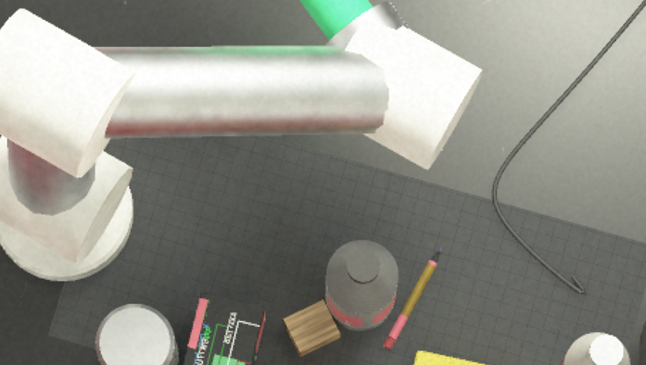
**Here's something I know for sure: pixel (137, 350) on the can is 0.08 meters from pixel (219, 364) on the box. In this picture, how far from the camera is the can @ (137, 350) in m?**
About 2.9 meters

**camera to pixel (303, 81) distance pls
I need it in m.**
About 2.72 meters

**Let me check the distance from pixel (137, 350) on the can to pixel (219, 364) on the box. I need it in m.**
0.08 meters

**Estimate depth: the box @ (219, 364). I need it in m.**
About 2.93 meters

